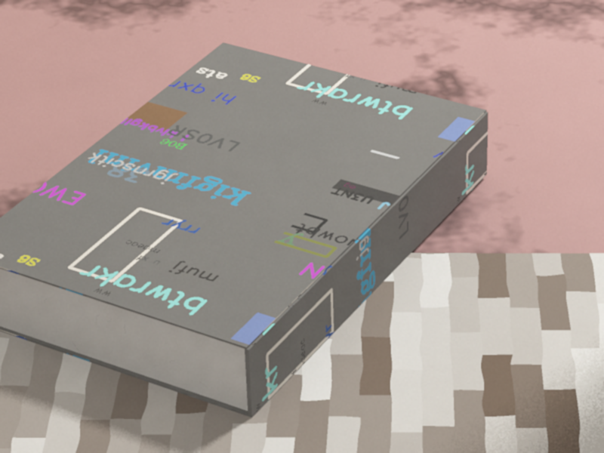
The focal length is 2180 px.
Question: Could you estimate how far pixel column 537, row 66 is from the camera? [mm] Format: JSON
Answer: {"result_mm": 1154}

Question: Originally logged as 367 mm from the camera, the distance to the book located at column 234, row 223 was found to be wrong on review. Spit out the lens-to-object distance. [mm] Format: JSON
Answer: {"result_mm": 963}

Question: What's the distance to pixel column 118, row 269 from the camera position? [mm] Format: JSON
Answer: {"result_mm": 935}

